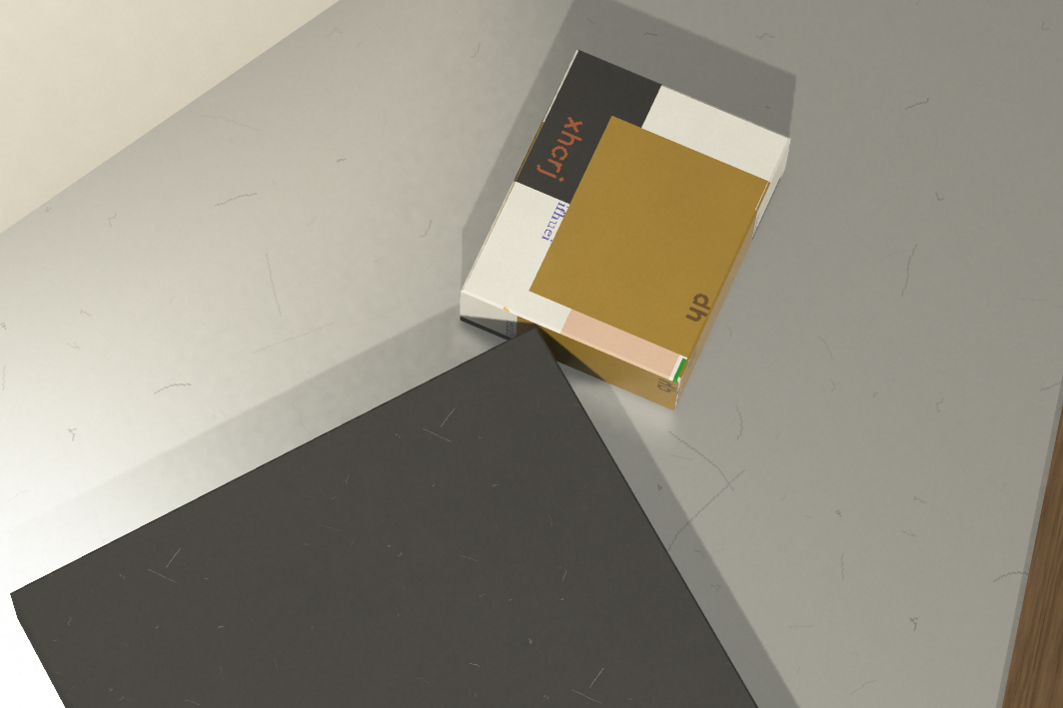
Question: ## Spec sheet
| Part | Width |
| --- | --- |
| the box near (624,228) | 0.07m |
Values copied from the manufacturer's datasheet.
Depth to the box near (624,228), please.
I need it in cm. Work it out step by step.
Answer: Physical size ≈ 7.0 cm (your figure)
Opposite edges: (514, 178), (733, 278)
Size in pixels = √((733 − 514)² + (278 − 178)²) = 241 px
Focal length ≈ 4580 px
Depth = focal length × physical size ÷ size in pixels = 4580 × 7.0 ÷ 241 = 133.0 cm
